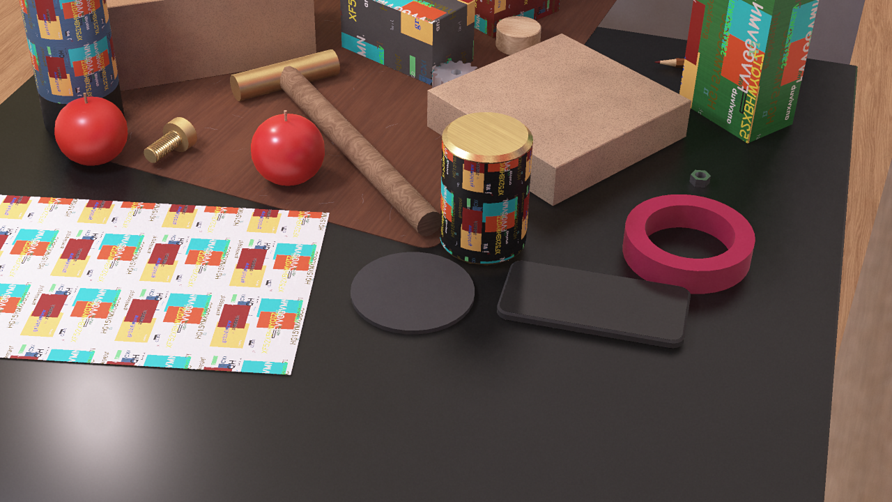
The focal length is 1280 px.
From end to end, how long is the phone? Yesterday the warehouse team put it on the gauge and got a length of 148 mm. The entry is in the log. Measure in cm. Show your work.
True size ≈ 14.8 cm, as given
No estimate is needed, so the answer is 14.8 cm.
